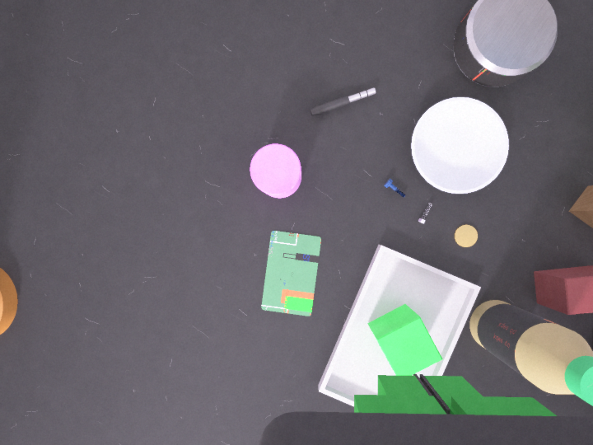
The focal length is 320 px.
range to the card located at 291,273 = 342 mm
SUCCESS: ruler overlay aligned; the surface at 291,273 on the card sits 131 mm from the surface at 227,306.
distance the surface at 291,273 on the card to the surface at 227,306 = 131 mm
